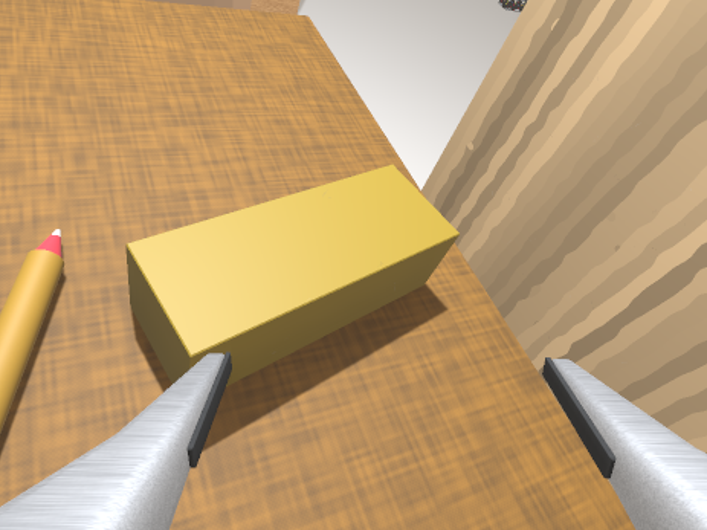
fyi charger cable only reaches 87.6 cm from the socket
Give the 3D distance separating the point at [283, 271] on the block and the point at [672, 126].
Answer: 41.6 cm or so.
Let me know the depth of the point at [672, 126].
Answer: The point at [672, 126] sits about 44.4 cm away.
